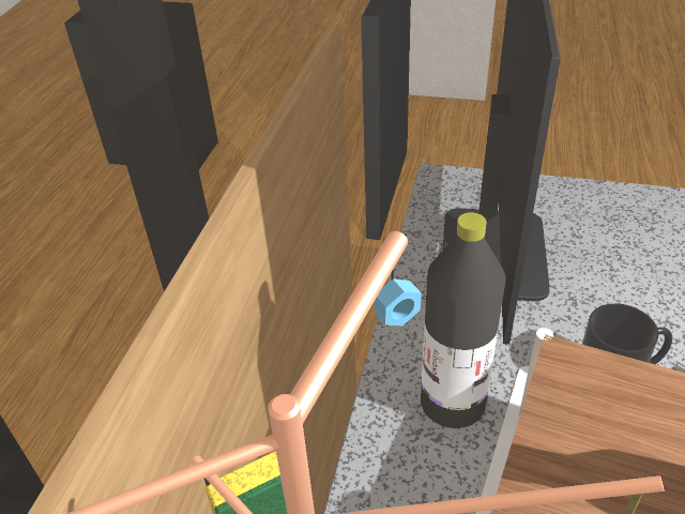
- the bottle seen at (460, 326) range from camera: 77.1 cm.
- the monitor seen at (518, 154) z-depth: 82.5 cm.
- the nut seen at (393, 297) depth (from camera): 41.3 cm.
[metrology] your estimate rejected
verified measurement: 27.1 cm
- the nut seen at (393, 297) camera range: 27.1 cm.
